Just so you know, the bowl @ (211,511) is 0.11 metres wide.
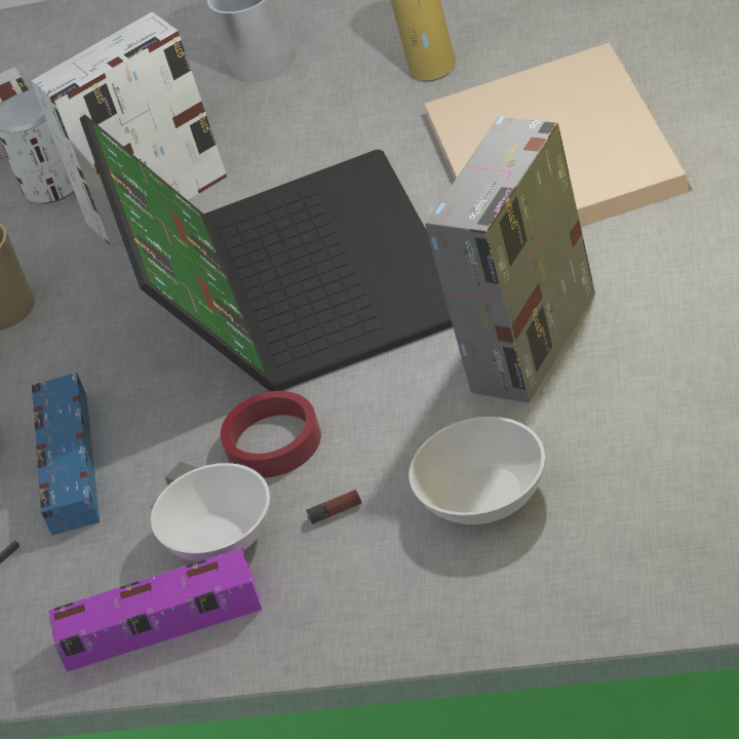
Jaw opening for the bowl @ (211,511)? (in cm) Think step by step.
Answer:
True span ≈ 11.0 cm, as given
Answer: 11.0 cm
